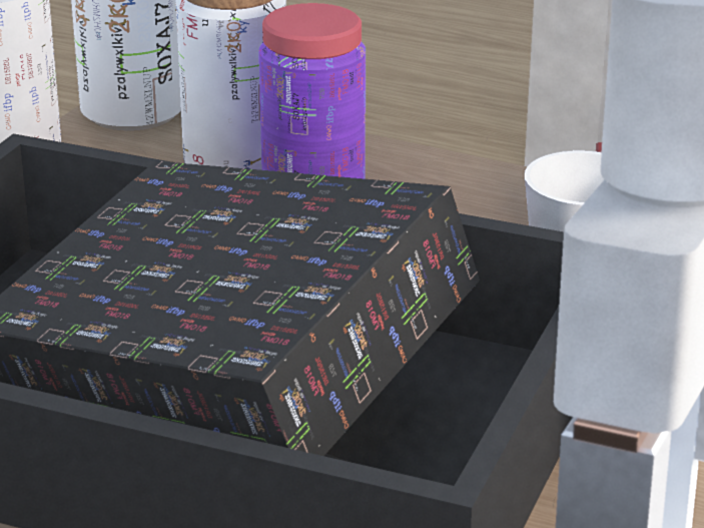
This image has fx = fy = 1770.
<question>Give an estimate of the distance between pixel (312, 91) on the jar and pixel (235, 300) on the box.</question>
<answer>27.5 centimeters</answer>
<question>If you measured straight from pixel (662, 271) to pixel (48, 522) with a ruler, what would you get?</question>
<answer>46.1 centimeters</answer>
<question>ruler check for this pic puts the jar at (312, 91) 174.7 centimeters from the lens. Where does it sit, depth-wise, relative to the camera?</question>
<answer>174.7 centimeters</answer>
